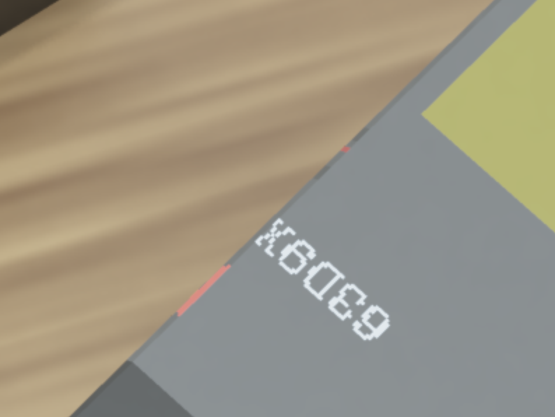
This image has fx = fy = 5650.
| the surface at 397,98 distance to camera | 656 millimetres |
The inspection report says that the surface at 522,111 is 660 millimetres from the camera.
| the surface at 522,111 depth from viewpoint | 660 millimetres |
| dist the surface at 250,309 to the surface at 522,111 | 42 millimetres |
